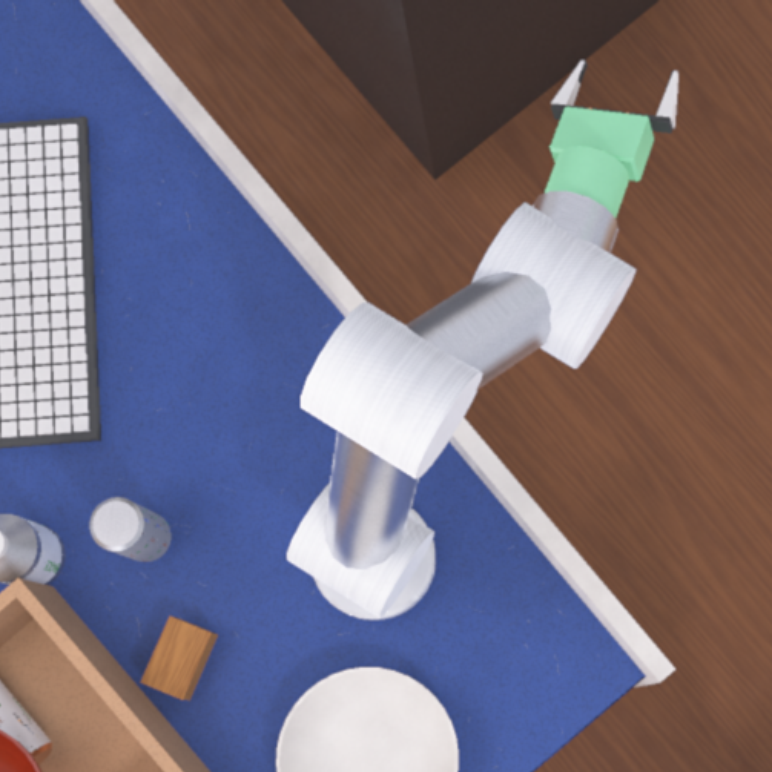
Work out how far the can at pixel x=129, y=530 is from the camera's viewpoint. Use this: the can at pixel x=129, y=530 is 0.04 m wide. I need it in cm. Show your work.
Actual size = 4.0 cm (as stated)
Opposite edges: (118, 553), (142, 507)
Apparent size = √((142 - 118)² + (553 - 507)²) = 52 px
Focal length ≈ 1680 px
Distance from the camera = focal length × actual size / apparent size = 1680 × 4.0 / 52 = 129.2 cm
